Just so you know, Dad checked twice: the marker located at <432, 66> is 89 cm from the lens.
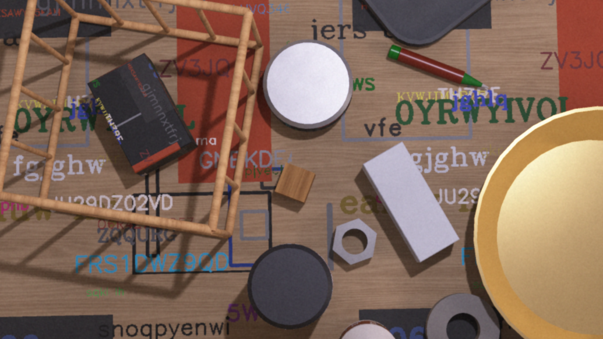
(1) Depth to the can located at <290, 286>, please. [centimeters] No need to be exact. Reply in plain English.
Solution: The depth of the can located at <290, 286> is 80 cm.
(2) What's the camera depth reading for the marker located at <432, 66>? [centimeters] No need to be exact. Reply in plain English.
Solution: The marker located at <432, 66> is at a depth of 89 cm.
